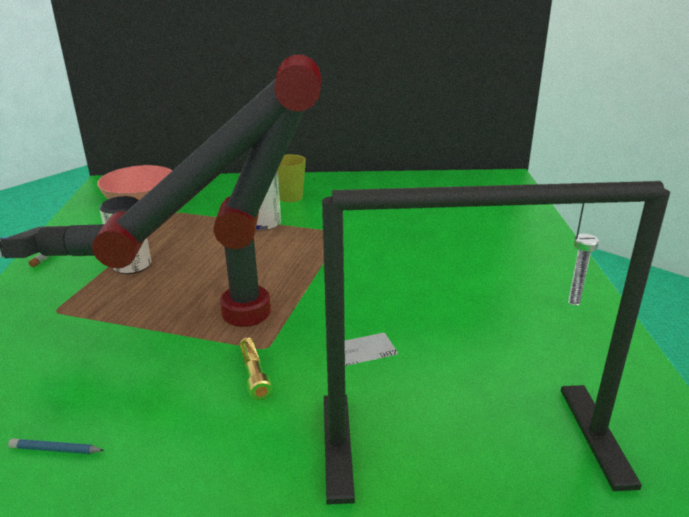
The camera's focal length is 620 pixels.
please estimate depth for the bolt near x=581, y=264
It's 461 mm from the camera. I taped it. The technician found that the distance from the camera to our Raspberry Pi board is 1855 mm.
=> 461 mm
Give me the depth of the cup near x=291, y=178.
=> about 980 mm
